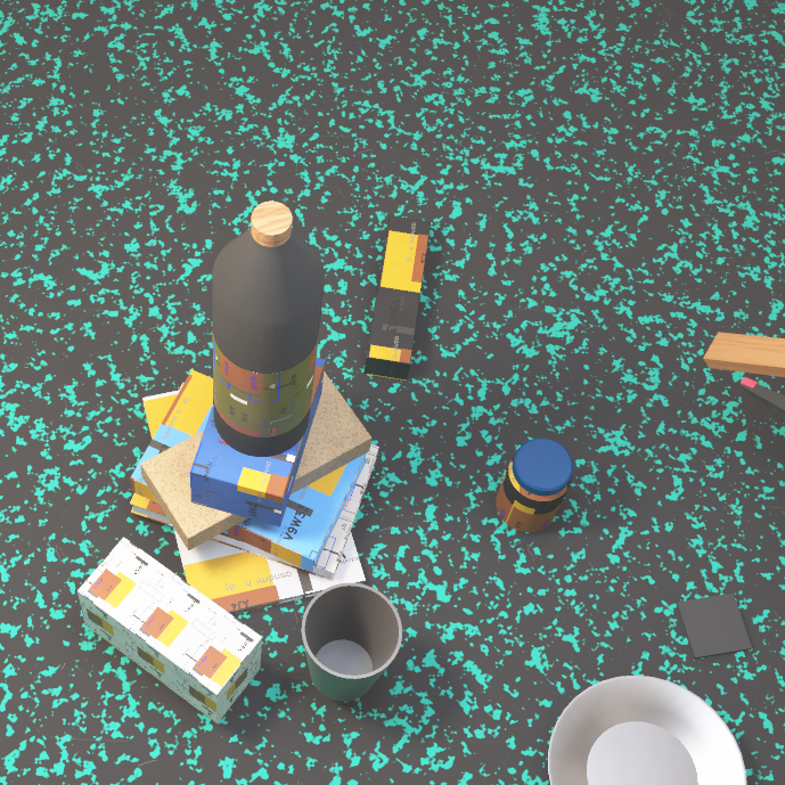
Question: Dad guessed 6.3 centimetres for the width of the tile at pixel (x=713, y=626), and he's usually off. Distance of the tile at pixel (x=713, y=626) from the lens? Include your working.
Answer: Real size ≈ 5.7 cm
Opposite edges: (686, 634), (741, 617)
Size in the image = √((741 - 686)² + (634 - 617)²) = 58 px
Focal length ≈ 1510 px
Depth = focal length × real size / size in the image = 1510 × 5.7 / 58 = 148.4 cm
